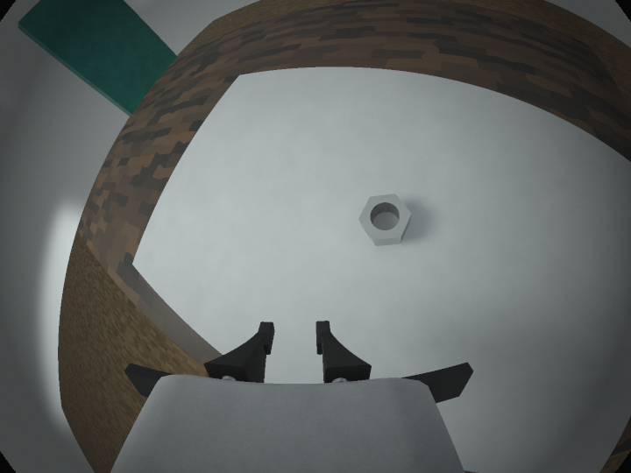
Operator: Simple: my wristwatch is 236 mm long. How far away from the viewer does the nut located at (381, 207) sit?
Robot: 166 mm
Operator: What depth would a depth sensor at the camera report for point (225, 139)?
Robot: 268 mm
